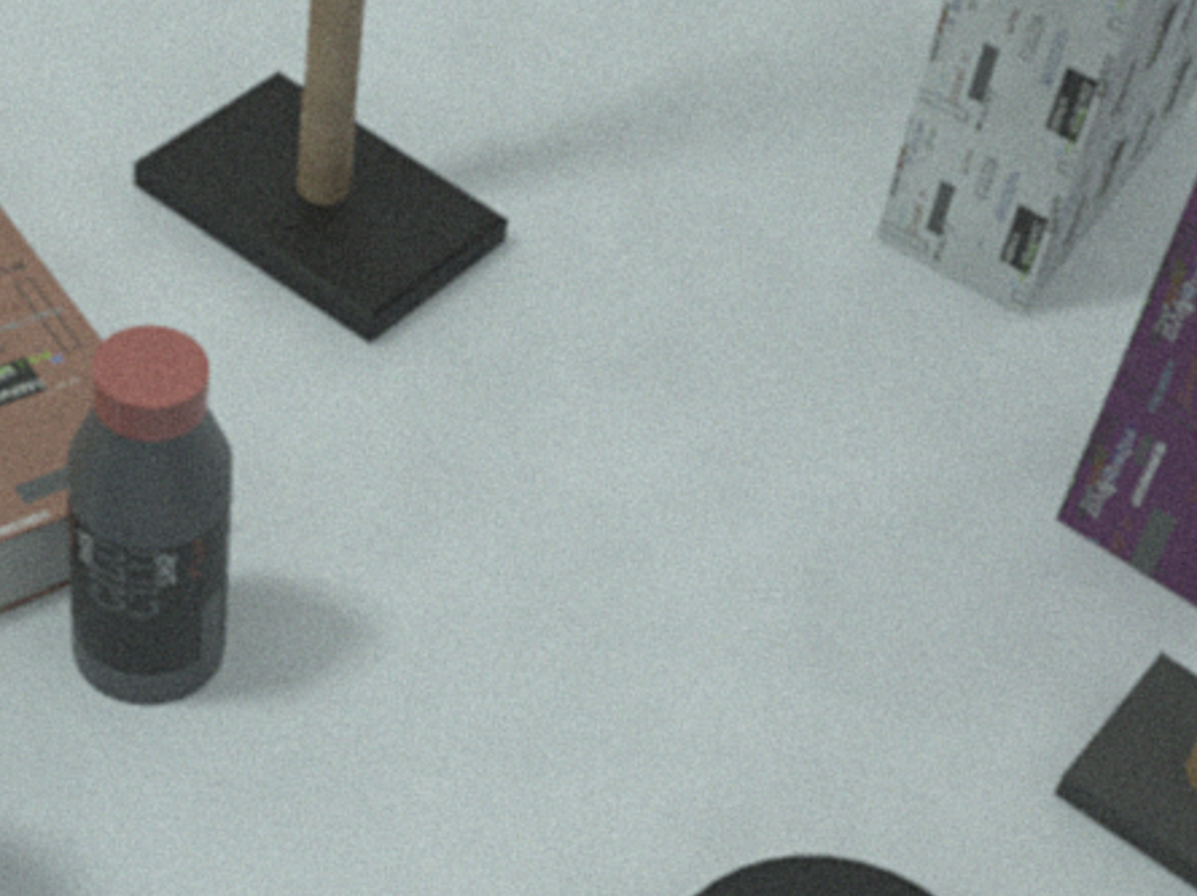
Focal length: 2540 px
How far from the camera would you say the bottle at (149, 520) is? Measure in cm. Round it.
That's 68 cm.
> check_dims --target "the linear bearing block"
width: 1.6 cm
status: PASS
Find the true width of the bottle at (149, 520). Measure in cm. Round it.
I'd put it at 4 cm.
